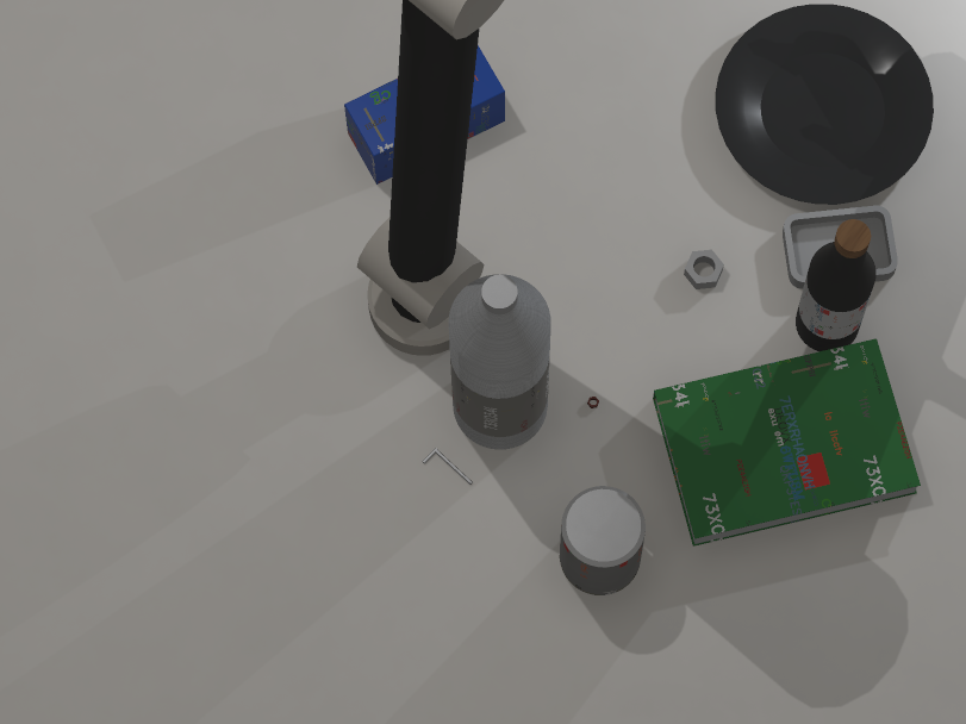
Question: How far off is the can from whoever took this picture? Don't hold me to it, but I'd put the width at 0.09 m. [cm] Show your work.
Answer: Actual size ≈ 7.3 cm
Endpoints: (560, 540), (643, 540)
Size in the image = 643 − 560 = 83 px
Focal length ≈ 3090 px
Distance from the camera = focal length × actual size / size in the image = 3090 × 7.3 / 83 = 271.8 cm
